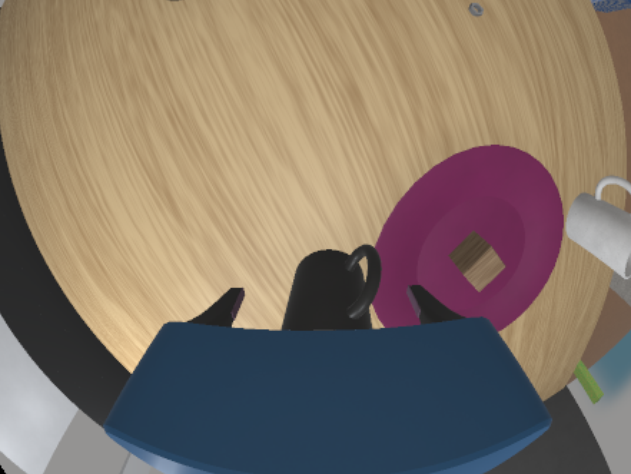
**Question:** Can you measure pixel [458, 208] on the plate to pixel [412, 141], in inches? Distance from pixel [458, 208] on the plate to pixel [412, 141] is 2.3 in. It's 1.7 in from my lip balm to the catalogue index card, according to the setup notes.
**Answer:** Straight line: 2.3 in.

